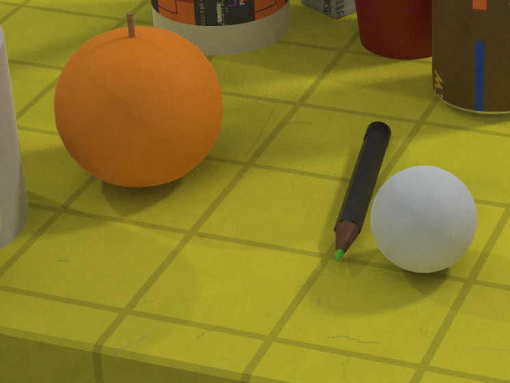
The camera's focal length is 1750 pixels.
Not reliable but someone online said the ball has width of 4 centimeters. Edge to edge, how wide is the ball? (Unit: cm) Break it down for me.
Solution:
Distance ≈ 64.0 cm
Edges: (370, 219), (476, 219)
Size in pixels = 476 − 370 = 106 px
Actual size = distance × size in pixels / focal length = 64.0 × 106 / 1750 = 3.9 cm
